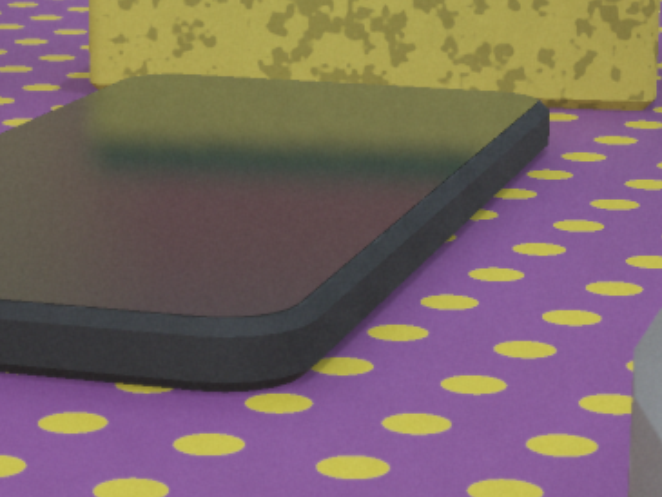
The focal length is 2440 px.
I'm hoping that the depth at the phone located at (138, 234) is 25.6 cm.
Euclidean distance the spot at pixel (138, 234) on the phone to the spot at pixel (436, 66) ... 14.4 cm
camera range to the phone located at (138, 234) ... 29.5 cm
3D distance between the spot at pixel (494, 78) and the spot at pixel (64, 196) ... 13.1 cm
